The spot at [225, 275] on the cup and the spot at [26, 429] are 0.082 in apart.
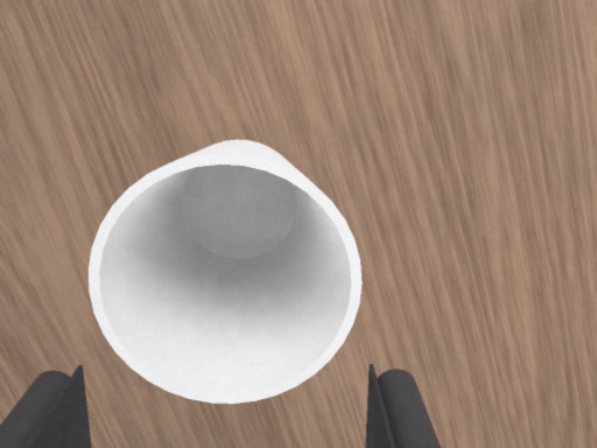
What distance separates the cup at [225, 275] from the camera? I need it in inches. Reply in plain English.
Maybe 9.6 in.
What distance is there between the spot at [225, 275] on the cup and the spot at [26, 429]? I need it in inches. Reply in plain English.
It looks closer to 6.4 in, so I'd double-check that 0.082 in.
